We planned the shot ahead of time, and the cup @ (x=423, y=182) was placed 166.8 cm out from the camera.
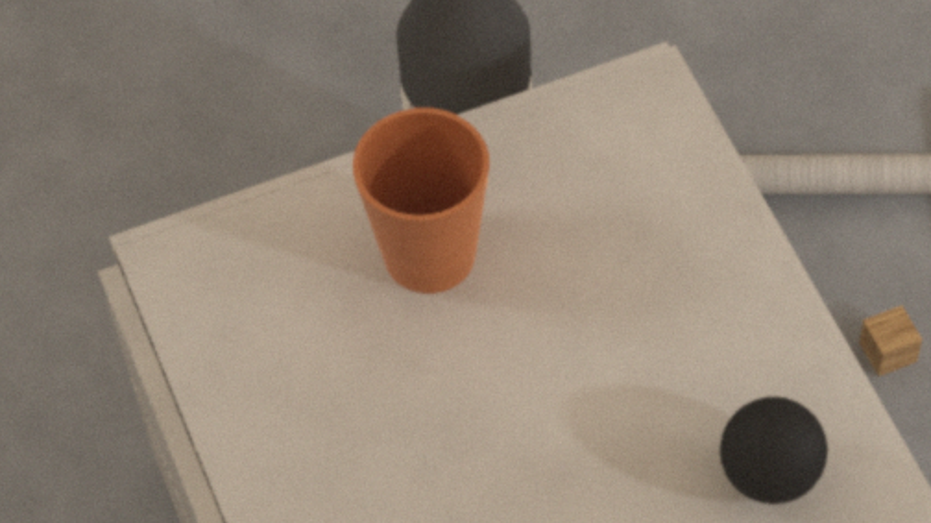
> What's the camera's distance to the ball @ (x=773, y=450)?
about 153.5 cm
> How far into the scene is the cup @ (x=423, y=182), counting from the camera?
166.8 cm
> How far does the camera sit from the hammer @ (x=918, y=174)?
about 204.5 cm
